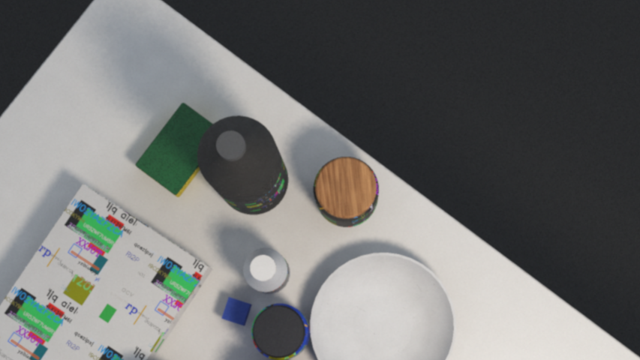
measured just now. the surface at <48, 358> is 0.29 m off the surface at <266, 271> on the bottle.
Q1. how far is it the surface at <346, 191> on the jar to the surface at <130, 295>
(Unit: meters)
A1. about 0.29 m

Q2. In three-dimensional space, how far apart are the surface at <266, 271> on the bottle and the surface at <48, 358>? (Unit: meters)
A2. 0.29 m

